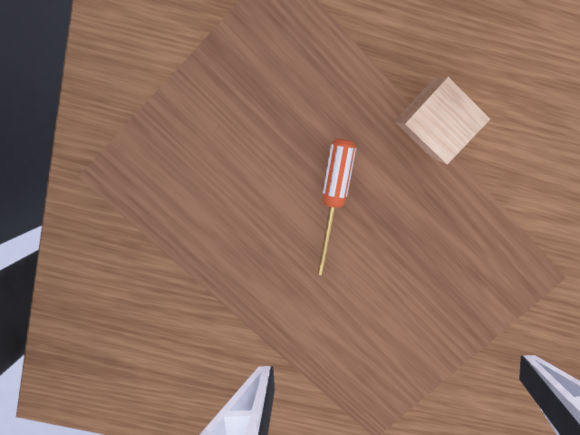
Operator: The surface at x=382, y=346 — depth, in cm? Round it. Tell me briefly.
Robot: 44 centimetres or so.
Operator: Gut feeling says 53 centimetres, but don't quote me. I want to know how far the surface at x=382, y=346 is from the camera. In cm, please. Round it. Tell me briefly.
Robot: Around 44 centimetres.
